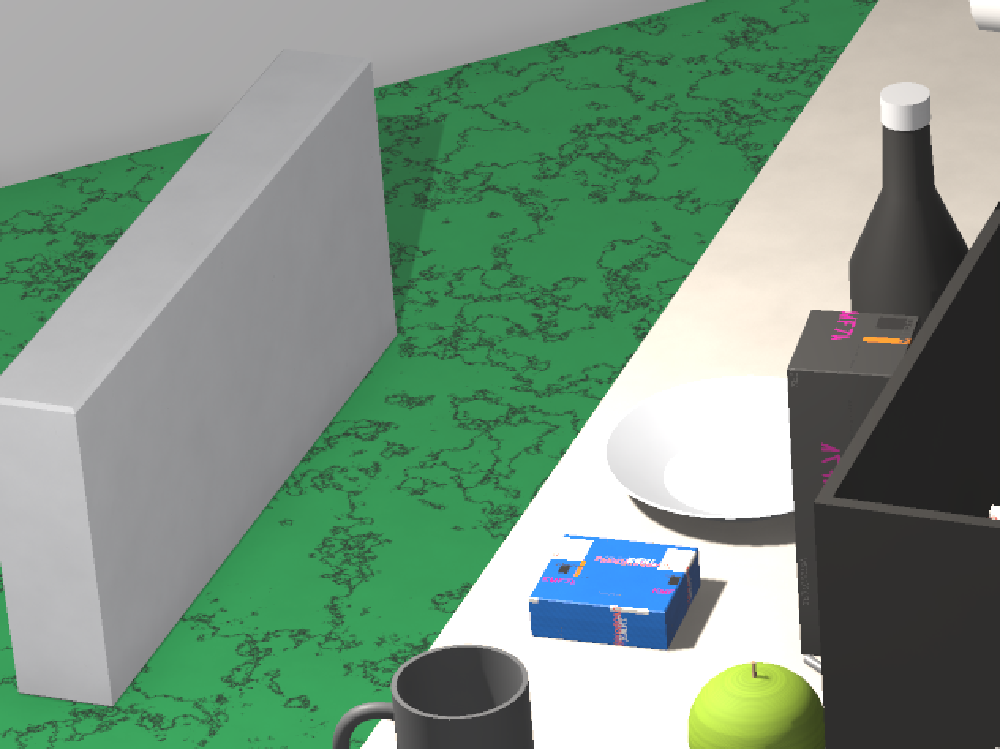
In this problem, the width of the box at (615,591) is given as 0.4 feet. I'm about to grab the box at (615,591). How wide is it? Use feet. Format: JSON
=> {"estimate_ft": 0.4}
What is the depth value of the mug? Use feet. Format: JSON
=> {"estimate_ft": 13.8}
